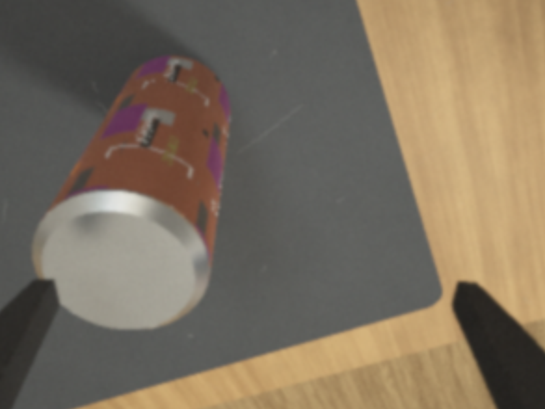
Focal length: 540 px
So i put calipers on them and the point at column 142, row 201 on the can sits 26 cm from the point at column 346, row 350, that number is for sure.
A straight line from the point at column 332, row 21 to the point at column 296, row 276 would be 15 cm long.
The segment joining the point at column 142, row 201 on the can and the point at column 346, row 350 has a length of 26 cm.
